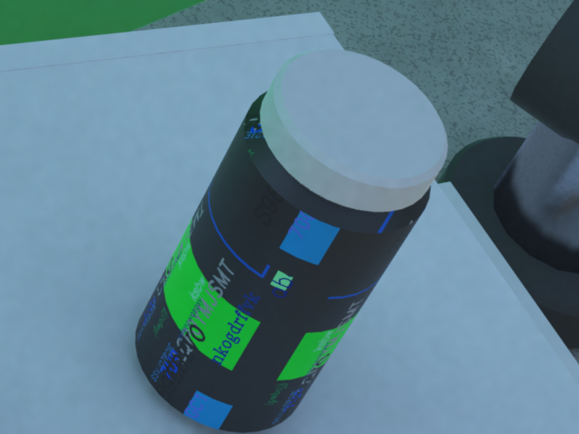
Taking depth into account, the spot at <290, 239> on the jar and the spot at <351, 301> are 0.04 meters apart.
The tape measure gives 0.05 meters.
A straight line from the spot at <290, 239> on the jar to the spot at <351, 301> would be 0.05 meters long.
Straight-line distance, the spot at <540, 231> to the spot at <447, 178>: 0.08 meters.
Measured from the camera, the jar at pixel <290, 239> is 0.75 meters away.
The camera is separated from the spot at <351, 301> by 0.79 meters.
